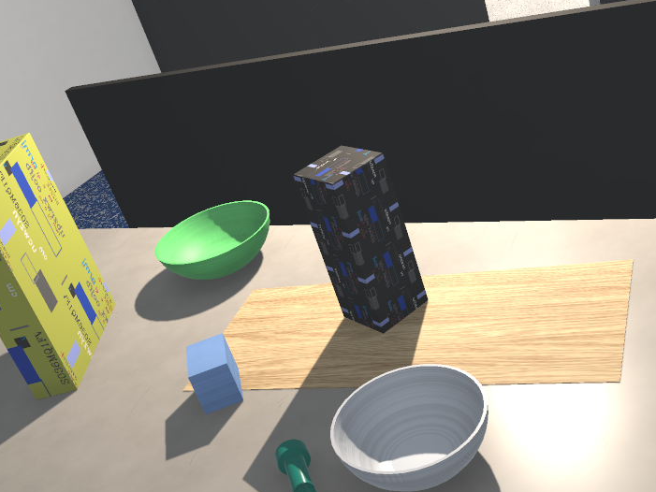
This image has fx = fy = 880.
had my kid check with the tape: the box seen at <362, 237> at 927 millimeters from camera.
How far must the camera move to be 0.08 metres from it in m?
0.847 metres
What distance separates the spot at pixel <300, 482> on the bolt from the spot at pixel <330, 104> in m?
0.817 metres
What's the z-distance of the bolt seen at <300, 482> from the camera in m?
0.769 metres
